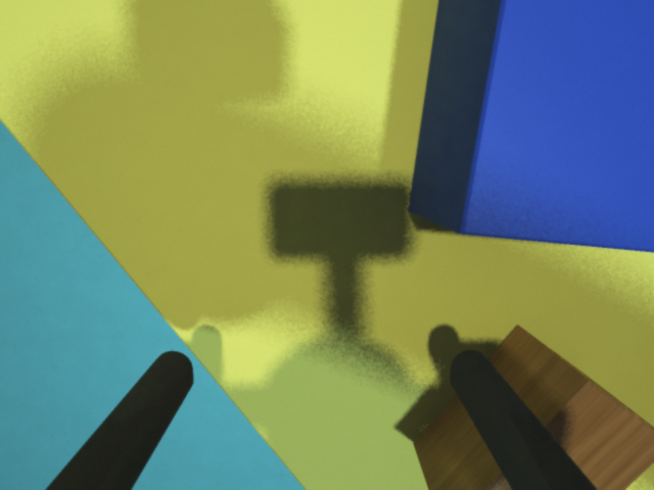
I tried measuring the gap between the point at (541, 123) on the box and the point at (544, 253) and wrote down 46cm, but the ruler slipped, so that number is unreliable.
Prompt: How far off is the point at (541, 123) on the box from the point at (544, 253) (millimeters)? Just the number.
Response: 86

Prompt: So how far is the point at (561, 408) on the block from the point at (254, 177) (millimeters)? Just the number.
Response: 140

